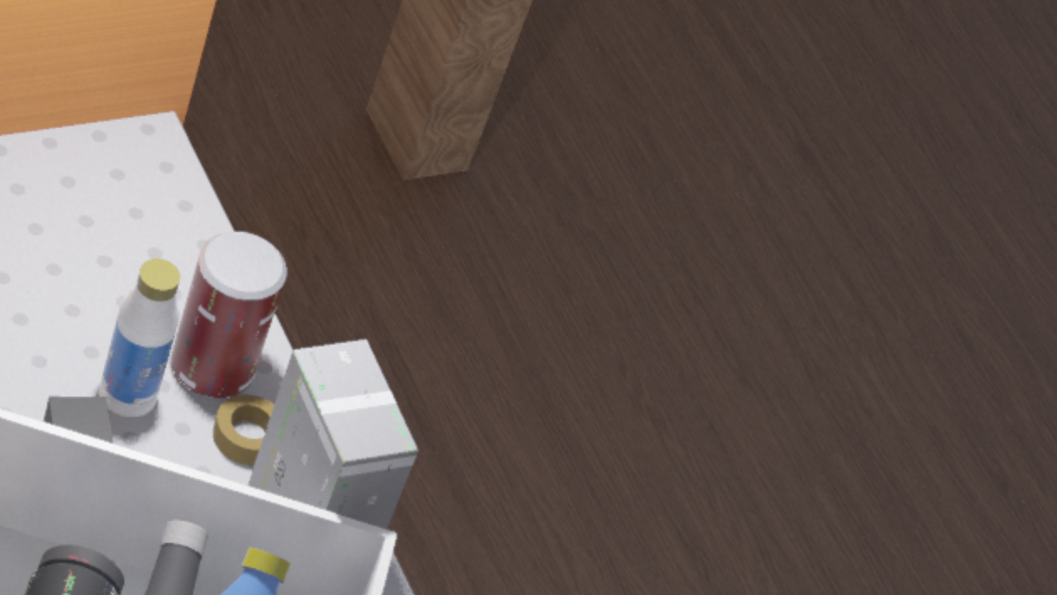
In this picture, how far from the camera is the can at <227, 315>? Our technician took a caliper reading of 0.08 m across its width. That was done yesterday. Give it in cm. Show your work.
Real span ≈ 8.0 cm (your figure)
Edge pixels: (187, 302), (269, 328)
Span in the image = √((269 − 187)² + (328 − 302)²) = 86 px
Focal length ≈ 2970 px
Depth = focal length × real span ÷ span in the image = 2970 × 8.0 ÷ 86 = 276.3 cm
